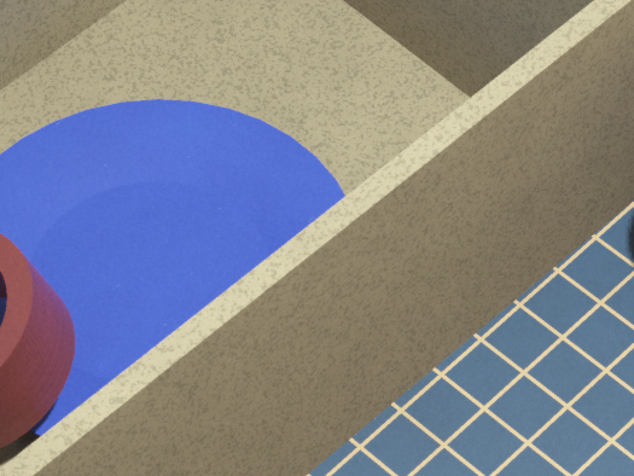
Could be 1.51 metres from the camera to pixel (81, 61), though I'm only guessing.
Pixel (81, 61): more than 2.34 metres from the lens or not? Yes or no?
no
